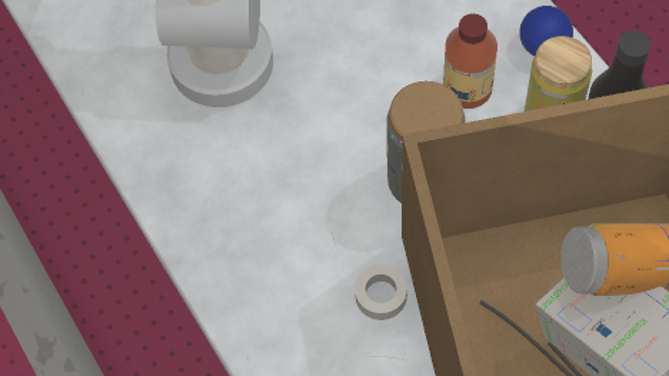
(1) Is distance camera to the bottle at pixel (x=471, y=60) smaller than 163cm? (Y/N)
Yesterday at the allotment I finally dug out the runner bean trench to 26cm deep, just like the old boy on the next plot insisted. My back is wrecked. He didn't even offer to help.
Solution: Y
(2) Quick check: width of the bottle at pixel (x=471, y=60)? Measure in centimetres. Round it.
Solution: approx. 5cm
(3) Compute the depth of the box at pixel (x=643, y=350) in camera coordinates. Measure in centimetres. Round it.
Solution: approx. 115cm
